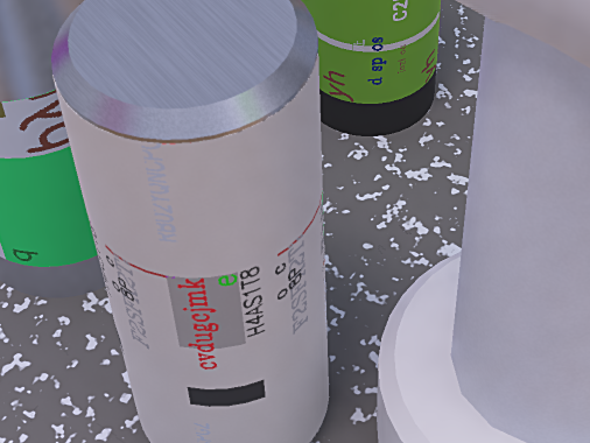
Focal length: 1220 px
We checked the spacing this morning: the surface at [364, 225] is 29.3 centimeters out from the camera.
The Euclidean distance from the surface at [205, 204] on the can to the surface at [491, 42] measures 4.8 centimeters.
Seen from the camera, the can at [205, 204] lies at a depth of 18.3 centimeters.
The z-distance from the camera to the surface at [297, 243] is 20.2 centimeters.
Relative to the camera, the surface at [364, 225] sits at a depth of 29.3 centimeters.
